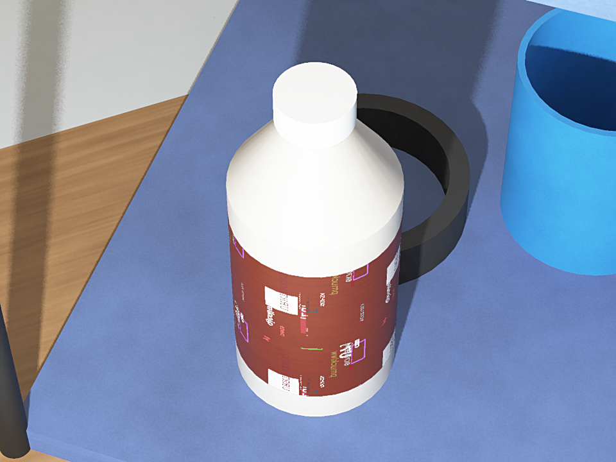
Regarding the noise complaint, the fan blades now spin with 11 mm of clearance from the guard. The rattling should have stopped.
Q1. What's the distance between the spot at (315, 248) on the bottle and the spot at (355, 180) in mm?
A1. approx. 29 mm

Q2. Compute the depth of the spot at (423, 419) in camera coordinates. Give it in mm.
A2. approx. 750 mm

